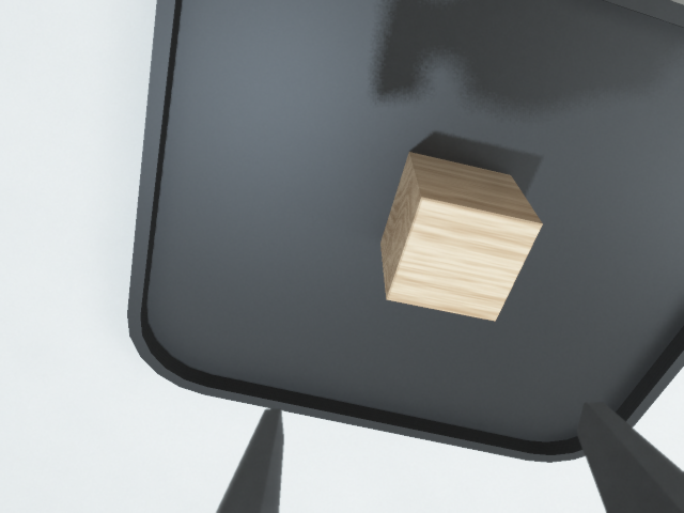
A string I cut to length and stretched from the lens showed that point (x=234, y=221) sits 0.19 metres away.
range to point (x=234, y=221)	0.19 metres
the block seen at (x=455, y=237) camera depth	0.152 metres
